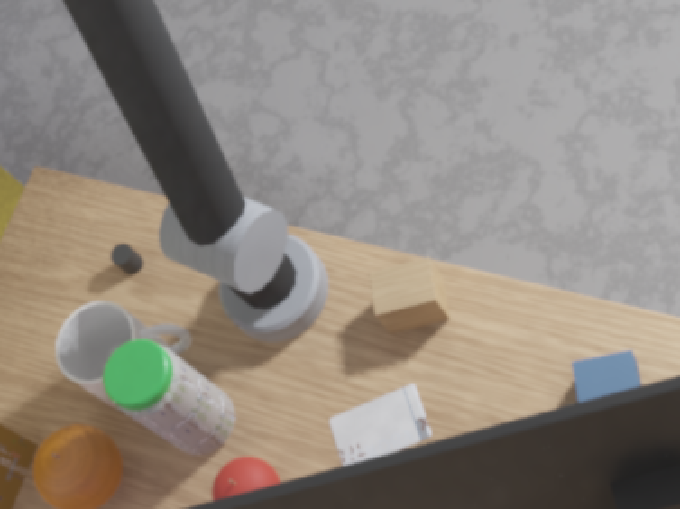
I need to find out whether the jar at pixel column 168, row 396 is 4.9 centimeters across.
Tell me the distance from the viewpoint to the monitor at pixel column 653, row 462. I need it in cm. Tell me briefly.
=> The camera is separated from the monitor at pixel column 653, row 462 by 91.6 centimeters.
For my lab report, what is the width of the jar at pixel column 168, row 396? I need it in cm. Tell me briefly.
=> The physical width of the jar at pixel column 168, row 396 comes out to 6.2 centimeters.
